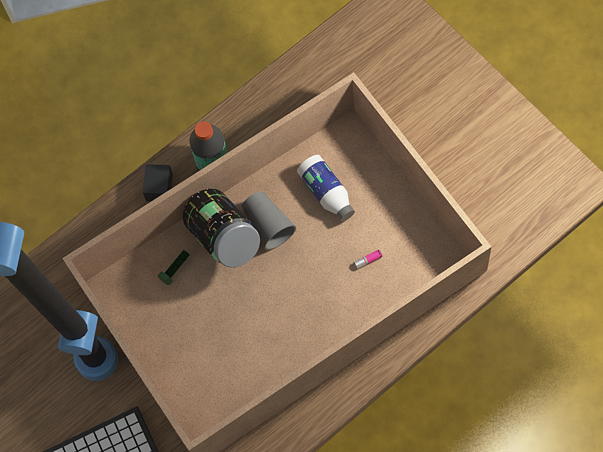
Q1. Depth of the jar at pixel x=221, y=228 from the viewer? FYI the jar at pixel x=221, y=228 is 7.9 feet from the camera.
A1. 7.9 feet

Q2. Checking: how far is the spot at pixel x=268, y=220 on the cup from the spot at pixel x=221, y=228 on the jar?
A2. about 0.4 feet

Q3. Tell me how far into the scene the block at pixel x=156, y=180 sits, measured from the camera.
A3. about 8.4 feet

